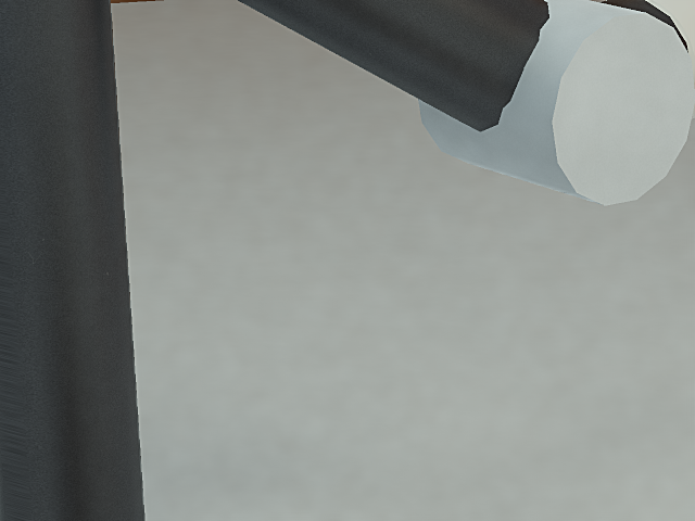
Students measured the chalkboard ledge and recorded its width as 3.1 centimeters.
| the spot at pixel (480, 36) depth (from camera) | 110 centimeters |
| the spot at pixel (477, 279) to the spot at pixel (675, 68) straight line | 106.1 centimeters |
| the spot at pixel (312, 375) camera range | 192.1 centimeters |
